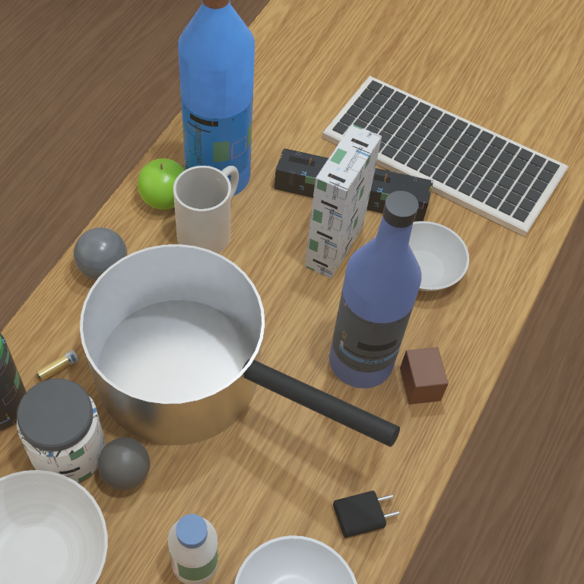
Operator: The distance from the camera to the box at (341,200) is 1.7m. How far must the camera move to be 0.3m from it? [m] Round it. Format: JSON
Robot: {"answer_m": 1.4}
